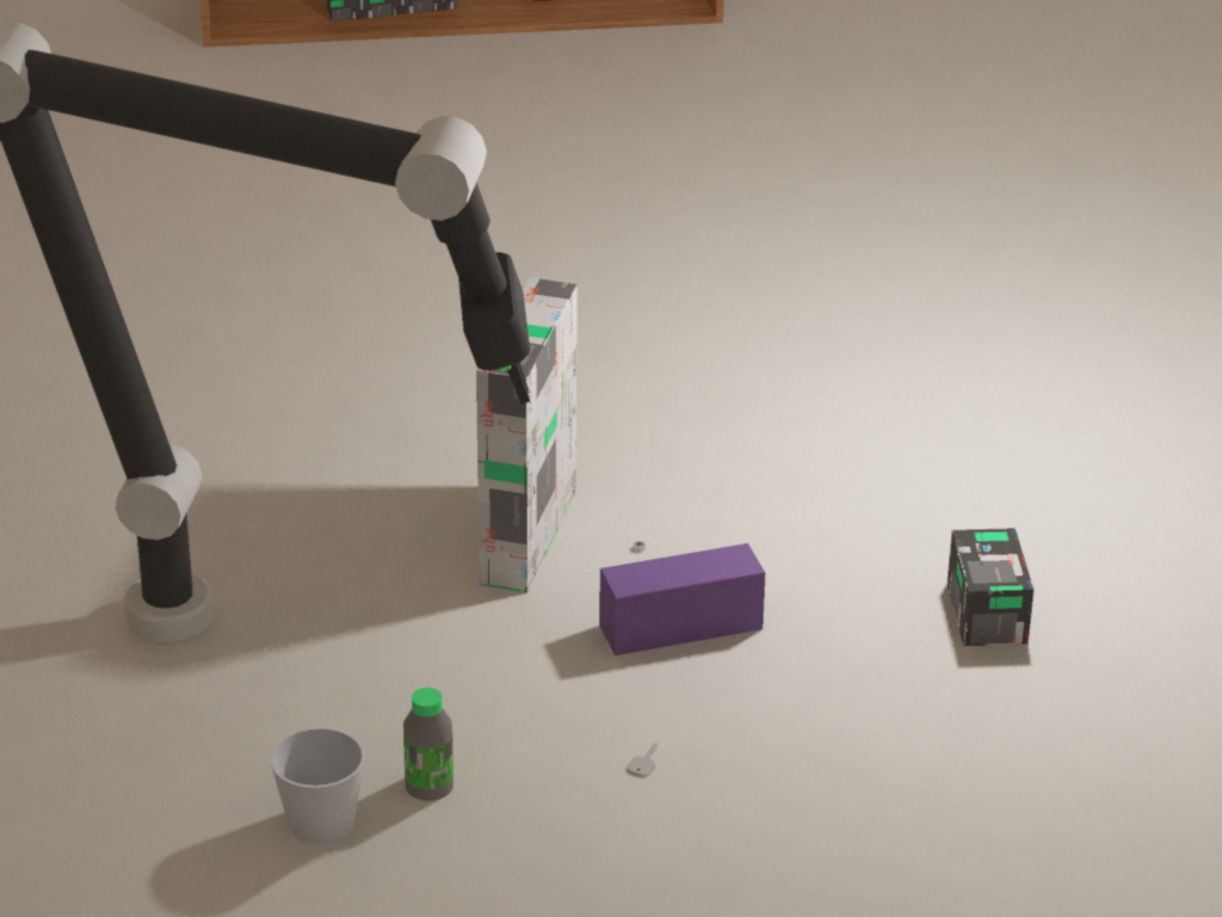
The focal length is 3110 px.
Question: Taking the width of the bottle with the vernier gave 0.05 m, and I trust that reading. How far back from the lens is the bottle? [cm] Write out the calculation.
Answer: Real span = 5.0 cm (as stated)
Endpoints: (403, 744), (452, 744)
Apparent span = 452 - 403 = 49 px
Distance from the camera = focal length · real span / apparent span = 3110 · 5.0 / 49 = 317.3 cm
